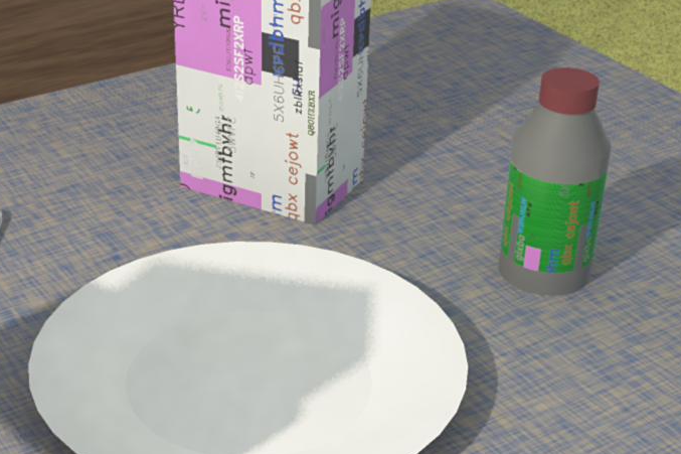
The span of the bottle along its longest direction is 12.5cm.
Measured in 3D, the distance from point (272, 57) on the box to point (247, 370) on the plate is 19.3cm.
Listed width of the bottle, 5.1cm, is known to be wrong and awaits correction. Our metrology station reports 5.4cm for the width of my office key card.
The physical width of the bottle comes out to 5cm.
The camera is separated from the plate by 69.1cm.
